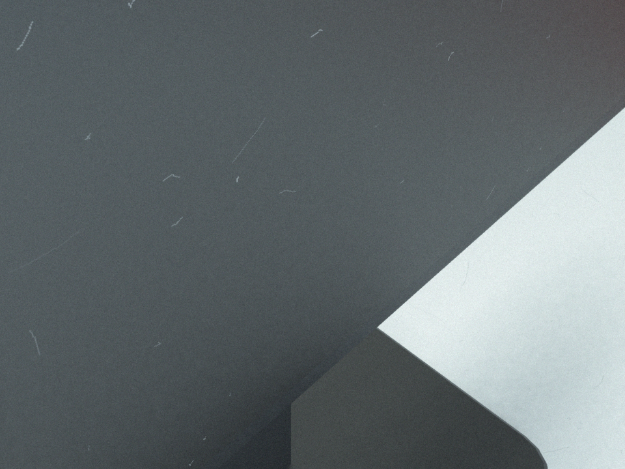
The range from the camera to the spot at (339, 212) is 39 centimetres.
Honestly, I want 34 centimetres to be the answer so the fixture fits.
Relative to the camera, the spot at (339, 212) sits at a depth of 39 centimetres.
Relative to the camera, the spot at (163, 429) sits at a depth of 38 centimetres.
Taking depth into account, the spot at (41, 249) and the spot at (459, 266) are 34 centimetres apart.
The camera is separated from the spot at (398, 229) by 43 centimetres.
